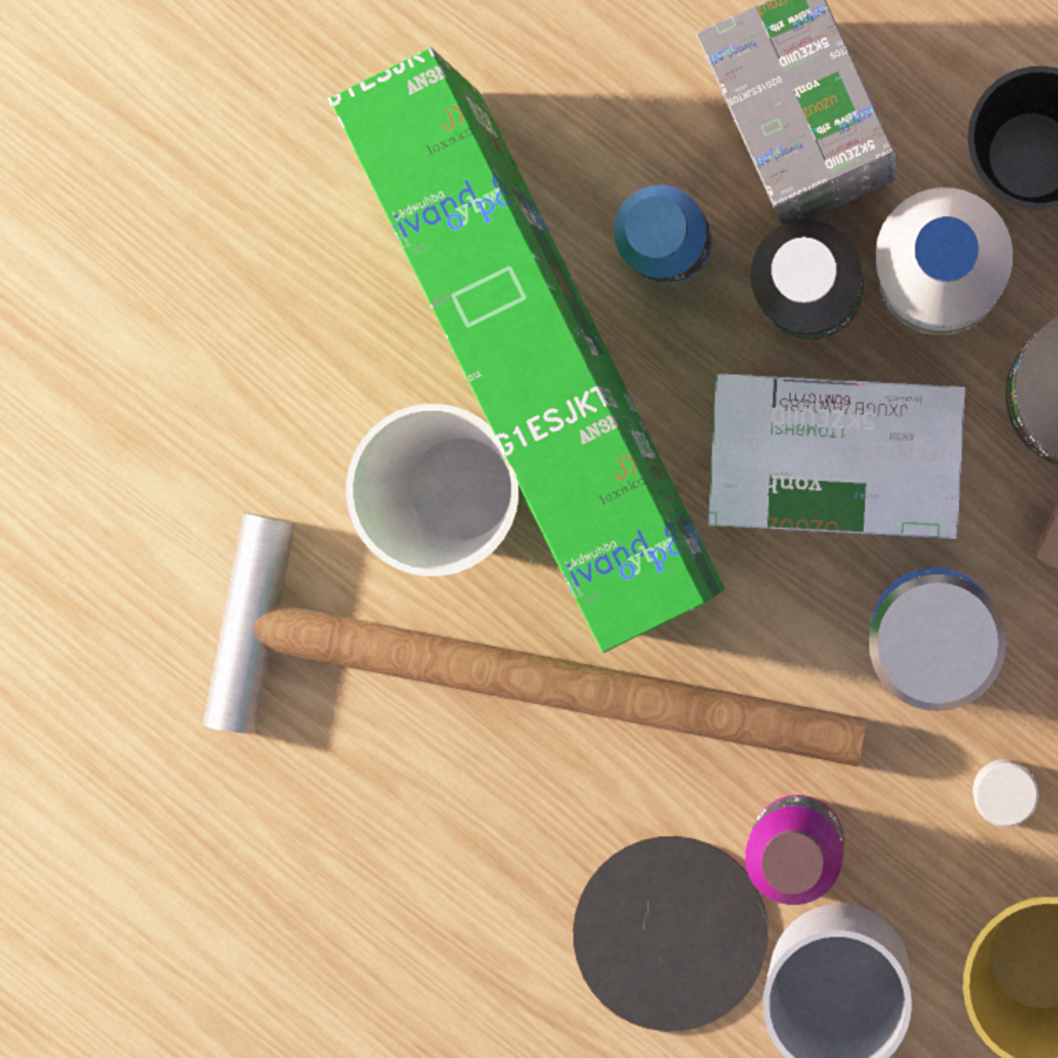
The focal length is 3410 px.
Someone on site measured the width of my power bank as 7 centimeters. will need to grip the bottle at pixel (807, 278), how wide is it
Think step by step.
Depth: about 164.3 cm
Edges: (751, 279), (863, 279)
Apparent span = 863 - 751 = 112 px
Actual span = depth * apparent span / focal length = 164.3 * 112 / 3410 = 5.4 cm
